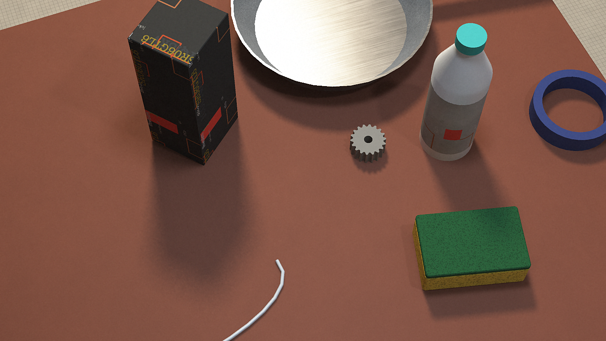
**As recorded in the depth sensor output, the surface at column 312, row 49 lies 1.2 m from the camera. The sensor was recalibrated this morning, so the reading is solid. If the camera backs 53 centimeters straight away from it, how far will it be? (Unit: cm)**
Going by the figure you gave, it's 173 centimeters.

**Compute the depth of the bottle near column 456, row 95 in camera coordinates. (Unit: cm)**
101.4 centimeters from the camera.

